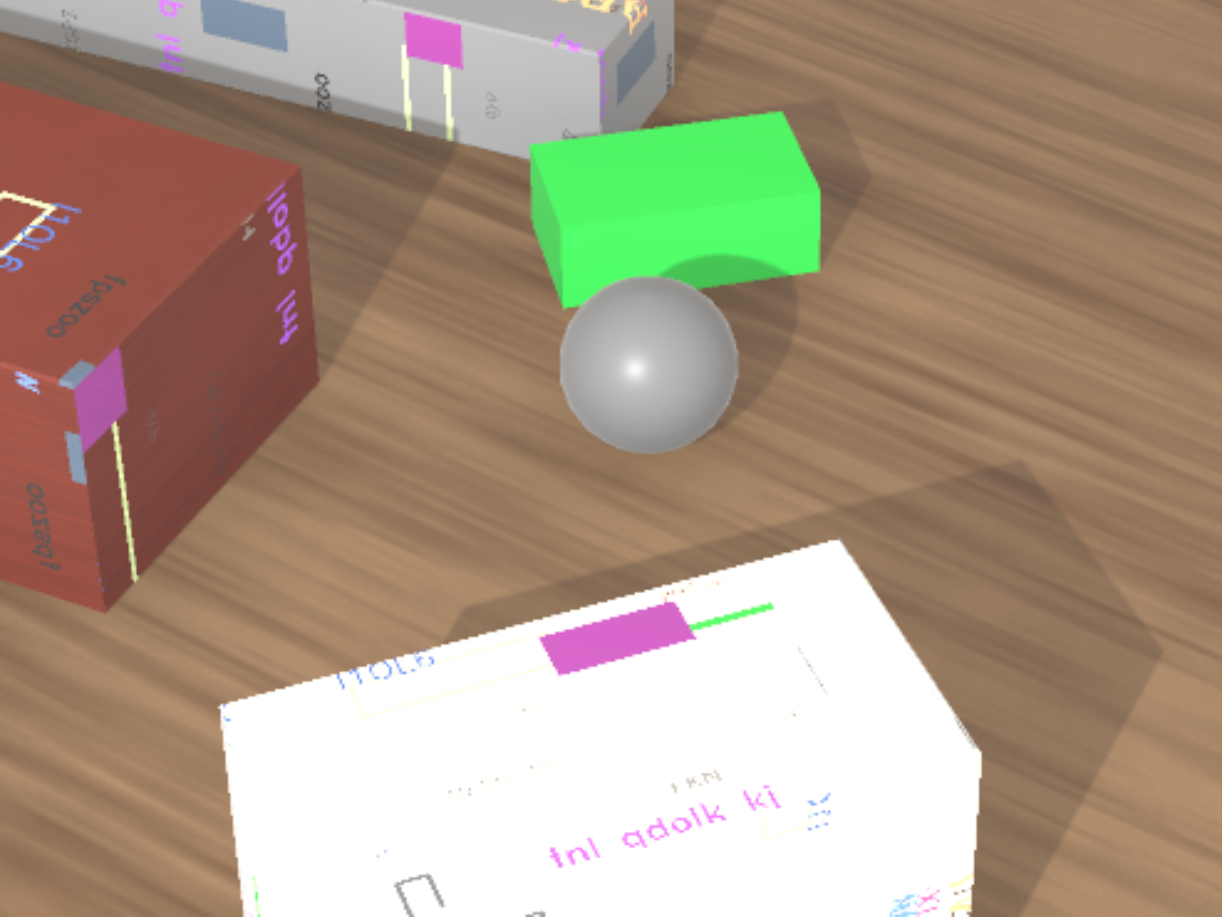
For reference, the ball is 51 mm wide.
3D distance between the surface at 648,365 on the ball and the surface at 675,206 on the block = 96 mm
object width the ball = 51 mm
